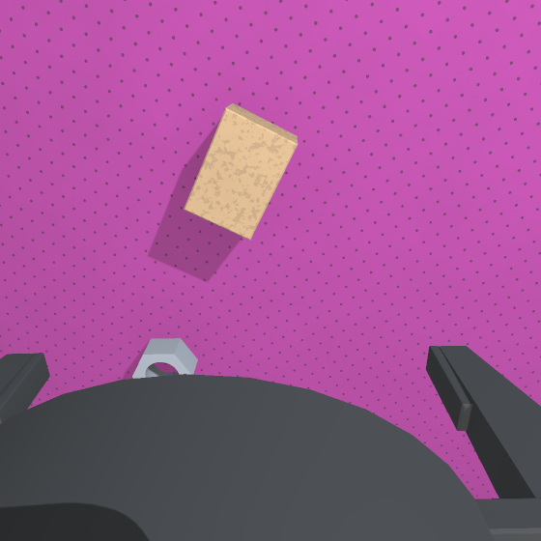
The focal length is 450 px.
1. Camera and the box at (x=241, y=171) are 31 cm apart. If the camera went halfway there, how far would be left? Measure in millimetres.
It works out to 155 millimetres.
